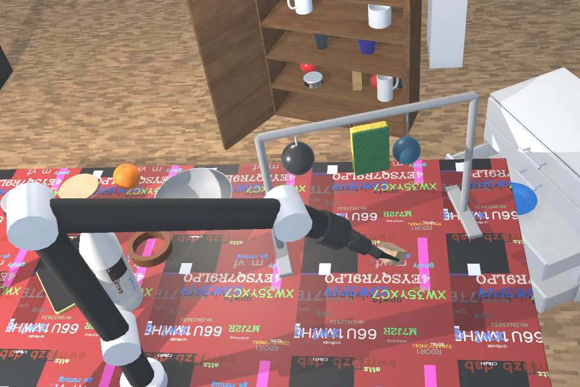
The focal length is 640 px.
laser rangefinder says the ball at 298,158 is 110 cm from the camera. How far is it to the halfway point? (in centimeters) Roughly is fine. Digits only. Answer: 55
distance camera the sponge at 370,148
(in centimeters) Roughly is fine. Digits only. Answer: 111
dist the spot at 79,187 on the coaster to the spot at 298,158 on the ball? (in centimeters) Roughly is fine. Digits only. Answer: 64
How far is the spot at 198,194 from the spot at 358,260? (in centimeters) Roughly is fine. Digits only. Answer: 40
